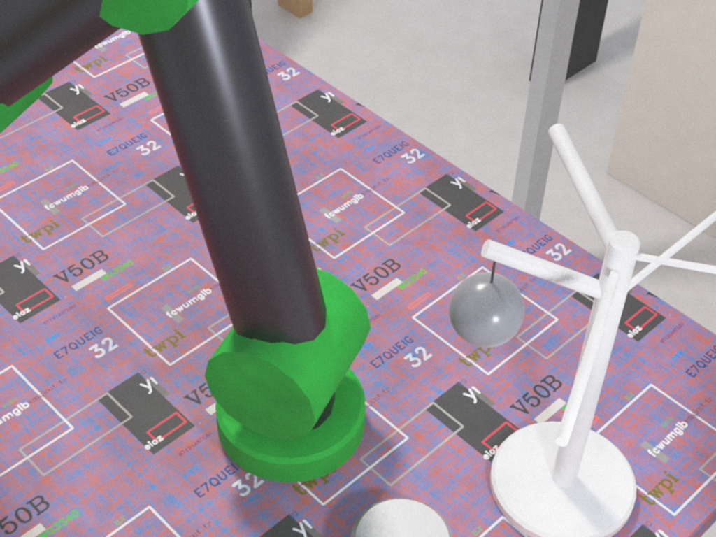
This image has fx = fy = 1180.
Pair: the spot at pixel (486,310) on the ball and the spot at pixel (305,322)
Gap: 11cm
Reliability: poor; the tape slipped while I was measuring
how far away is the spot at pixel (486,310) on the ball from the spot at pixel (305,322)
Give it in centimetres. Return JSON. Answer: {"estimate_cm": 16.6}
